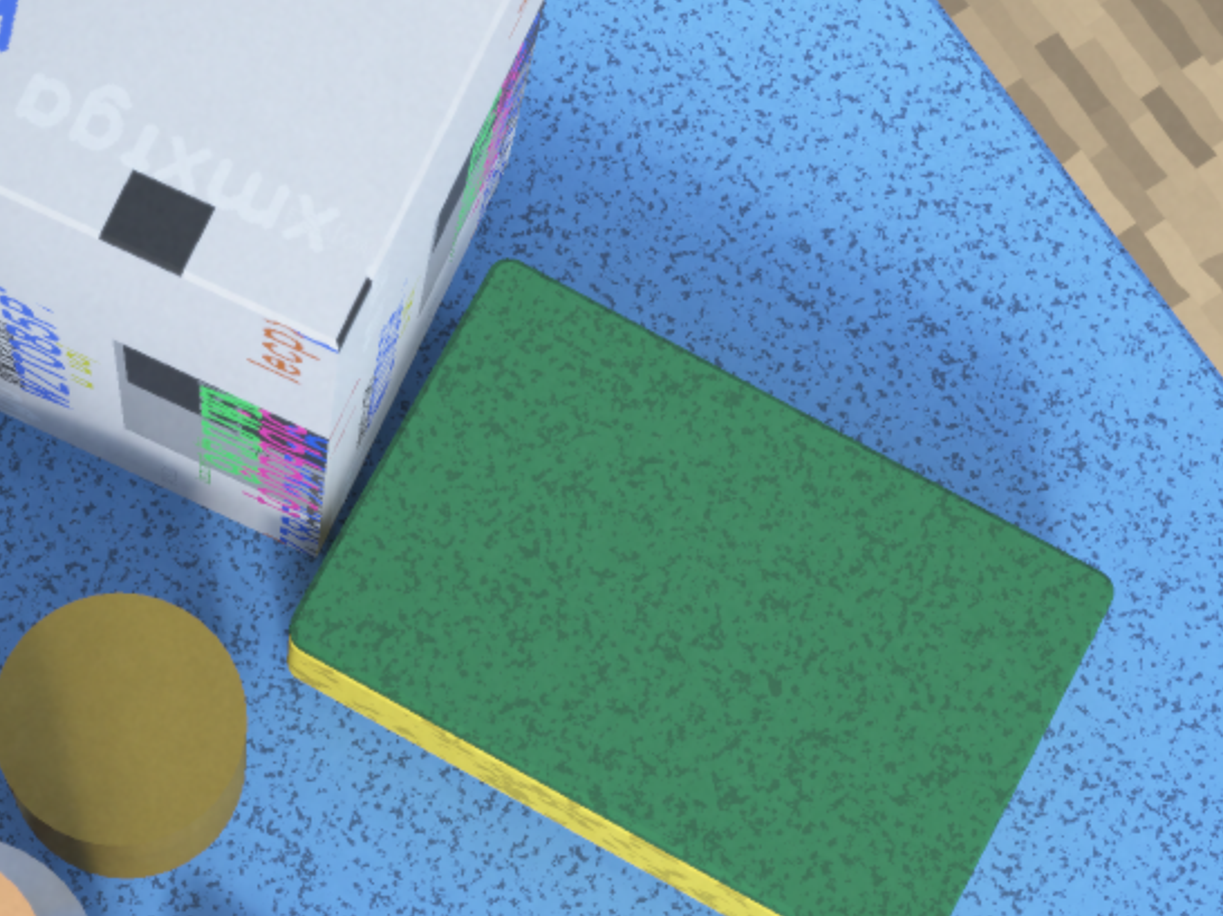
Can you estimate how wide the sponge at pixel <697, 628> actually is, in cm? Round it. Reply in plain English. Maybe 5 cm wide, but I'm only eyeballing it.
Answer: roughly 7 cm
